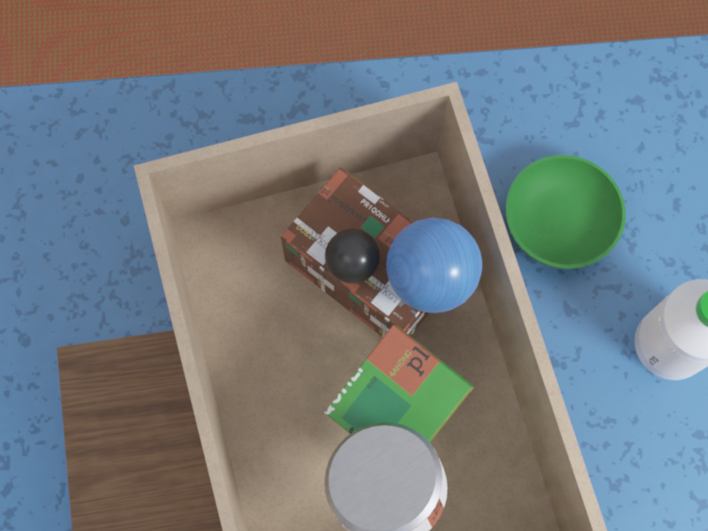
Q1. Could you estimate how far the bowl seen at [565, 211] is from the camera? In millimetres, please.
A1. 978 mm

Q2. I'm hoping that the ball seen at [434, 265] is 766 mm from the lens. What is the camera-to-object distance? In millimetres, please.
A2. 816 mm

